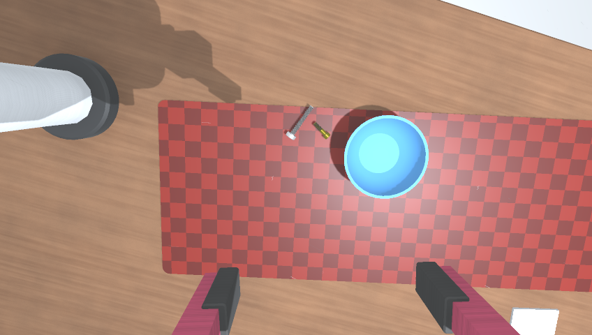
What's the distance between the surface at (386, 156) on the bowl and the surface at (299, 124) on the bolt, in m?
About 0.11 m

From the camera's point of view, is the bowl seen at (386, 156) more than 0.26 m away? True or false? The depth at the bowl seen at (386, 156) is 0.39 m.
True

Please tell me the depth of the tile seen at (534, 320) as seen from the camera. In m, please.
About 0.43 m

